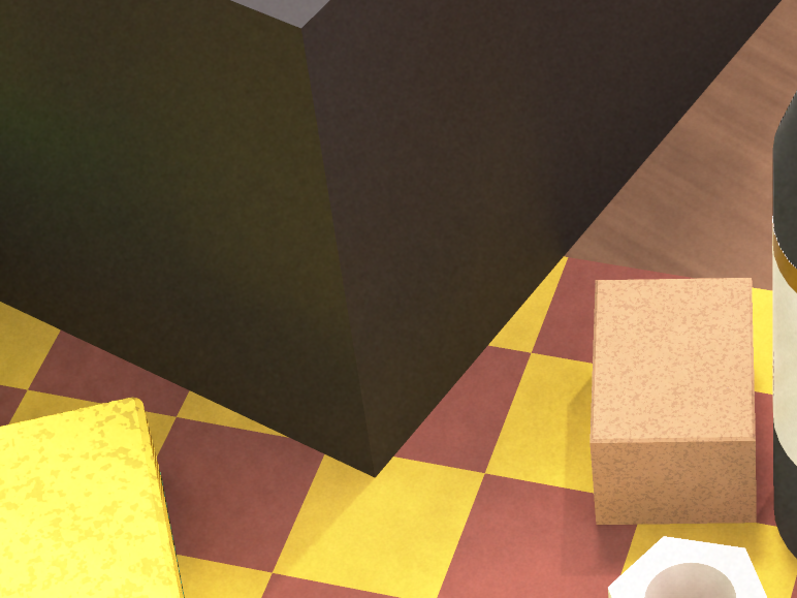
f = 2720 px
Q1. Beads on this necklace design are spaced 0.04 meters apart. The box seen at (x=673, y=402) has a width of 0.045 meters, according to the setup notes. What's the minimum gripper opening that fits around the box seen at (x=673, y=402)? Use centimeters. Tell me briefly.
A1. In reality, the box seen at (x=673, y=402) is 4.5 cm wide.

